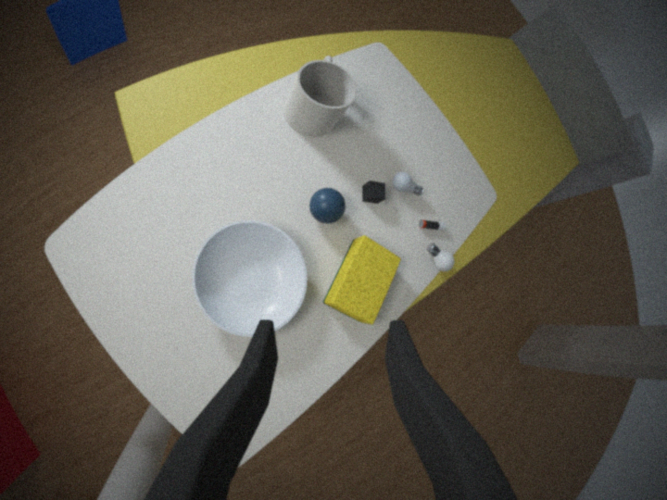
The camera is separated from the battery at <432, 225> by 470mm.
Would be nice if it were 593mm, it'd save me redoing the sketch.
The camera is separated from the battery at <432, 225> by 470mm.
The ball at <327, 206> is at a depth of 374mm.
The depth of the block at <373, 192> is 425mm.
